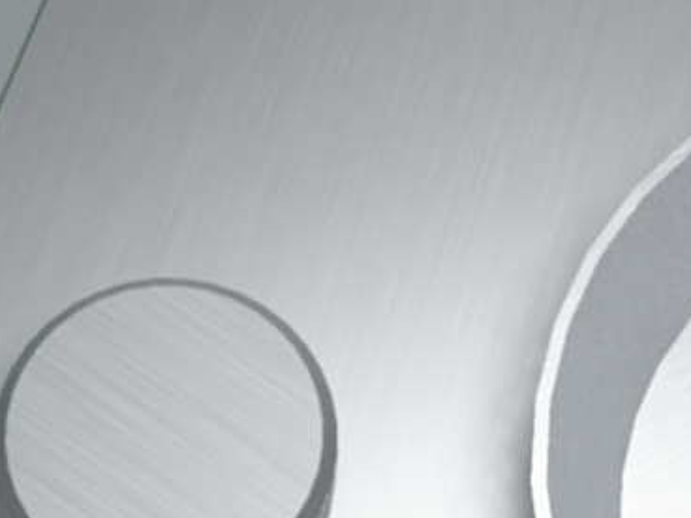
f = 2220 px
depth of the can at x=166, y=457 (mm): 537
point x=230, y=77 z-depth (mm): 620
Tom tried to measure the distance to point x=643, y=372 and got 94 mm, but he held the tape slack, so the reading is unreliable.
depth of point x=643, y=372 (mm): 578
